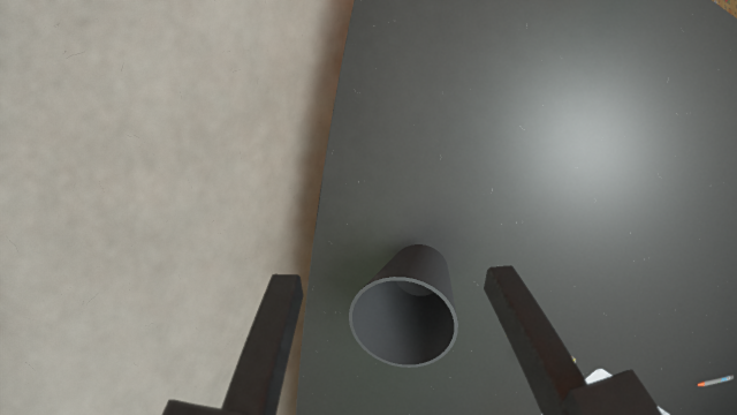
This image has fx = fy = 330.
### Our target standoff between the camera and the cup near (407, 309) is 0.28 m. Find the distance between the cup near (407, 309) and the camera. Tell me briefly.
Somewhere near 0.334 m.

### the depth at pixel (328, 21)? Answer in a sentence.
Pixel (328, 21) sits about 0.397 m away.

